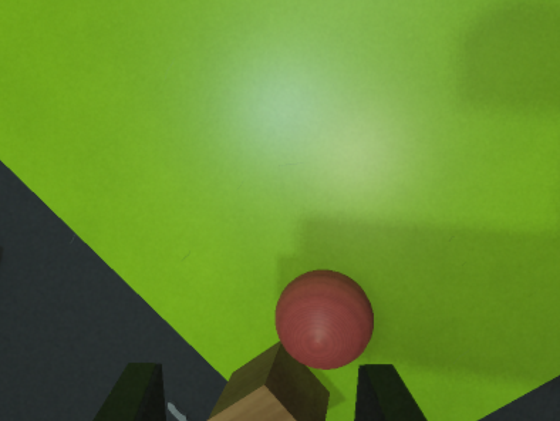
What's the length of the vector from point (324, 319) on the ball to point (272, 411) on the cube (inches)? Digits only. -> 2
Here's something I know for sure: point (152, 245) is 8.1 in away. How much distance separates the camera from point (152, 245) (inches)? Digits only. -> 8.1
